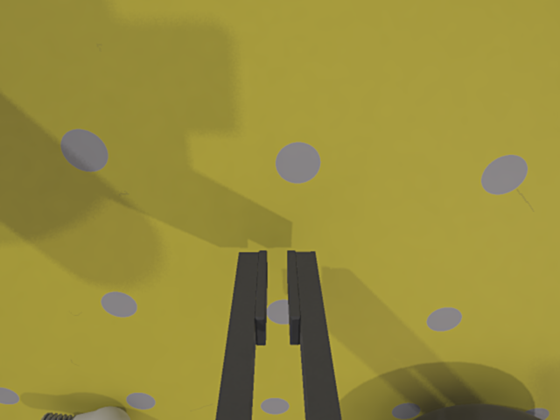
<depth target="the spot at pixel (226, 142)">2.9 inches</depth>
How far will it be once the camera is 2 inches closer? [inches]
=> That would be 0.9 inches.
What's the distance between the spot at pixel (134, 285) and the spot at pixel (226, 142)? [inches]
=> 1.8 inches
